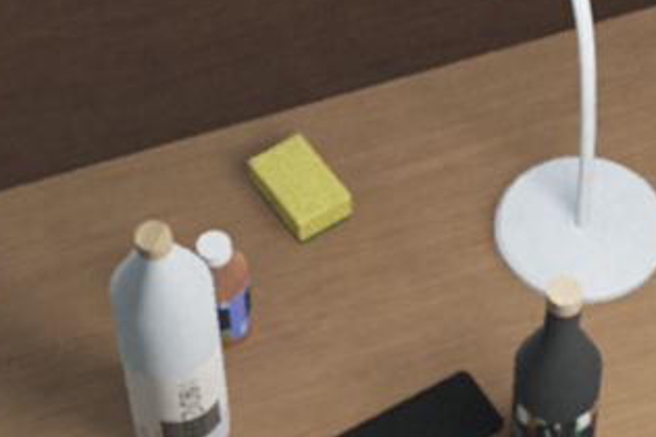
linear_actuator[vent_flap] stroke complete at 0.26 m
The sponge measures 0.07 m across.
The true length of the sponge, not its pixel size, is 0.1 m.
